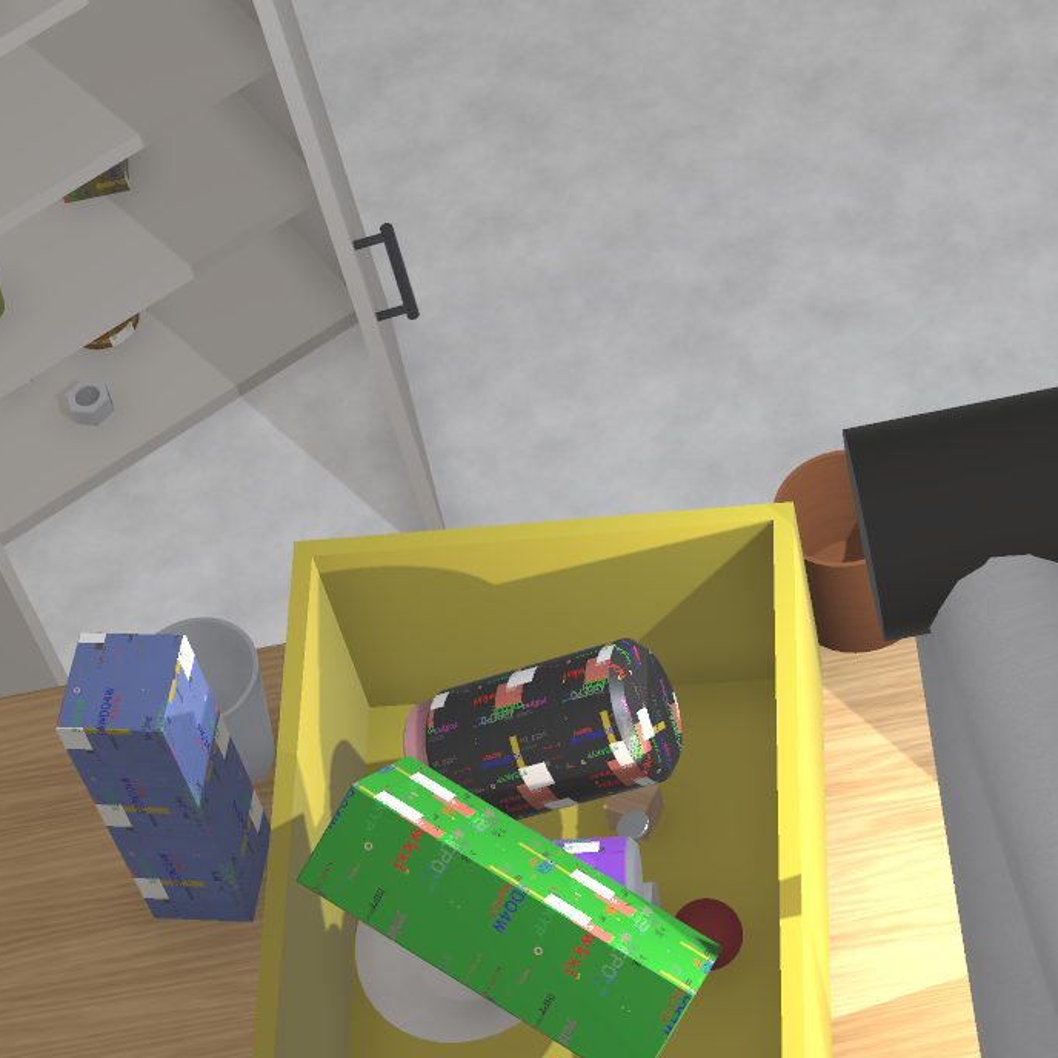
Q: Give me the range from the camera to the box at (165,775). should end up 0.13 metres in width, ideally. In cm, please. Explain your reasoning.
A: True span ~ 9.0 cm
Edge pixels: (97, 808), (234, 747)
Apparent span = sqrt((234 - 97)**2 + (808 - 747)**2) = 150 px
Focal length ~ 3410 px
Distance = focal length * true span / apparent span = 3410 * 9.0 / 150 = 204.6 cm
